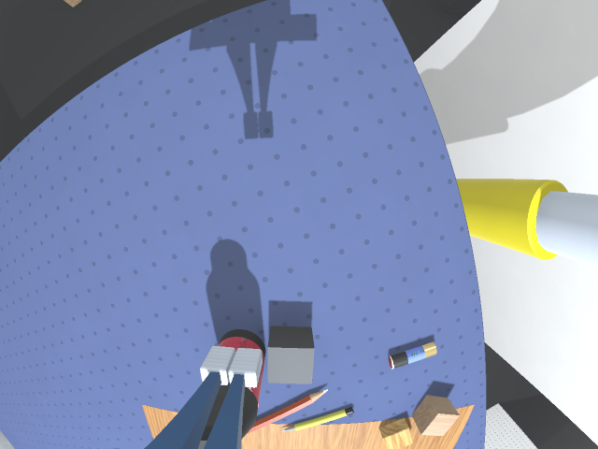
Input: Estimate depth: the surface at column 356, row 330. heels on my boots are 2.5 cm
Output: Depth: 26.5 cm.
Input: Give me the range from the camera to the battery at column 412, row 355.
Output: Maybe 25.8 cm.
